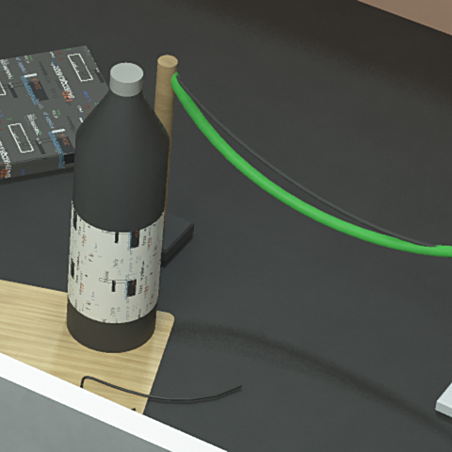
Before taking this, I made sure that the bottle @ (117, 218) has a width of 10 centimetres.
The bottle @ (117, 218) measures 10 centimetres across.
